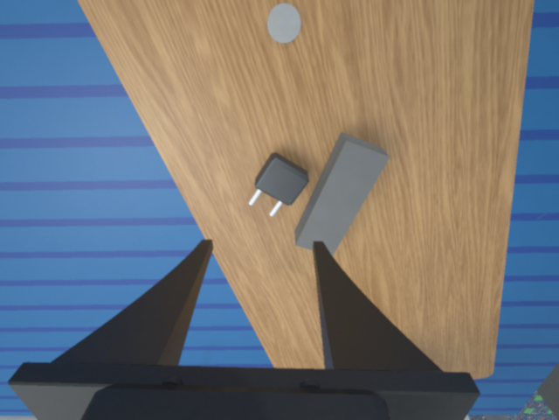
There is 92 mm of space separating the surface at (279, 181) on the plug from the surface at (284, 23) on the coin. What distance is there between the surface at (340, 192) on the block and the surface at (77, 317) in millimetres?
287
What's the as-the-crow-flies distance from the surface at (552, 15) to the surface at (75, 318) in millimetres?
437
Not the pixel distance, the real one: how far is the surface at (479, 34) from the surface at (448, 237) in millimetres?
145
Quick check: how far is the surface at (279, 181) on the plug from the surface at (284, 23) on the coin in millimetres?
92
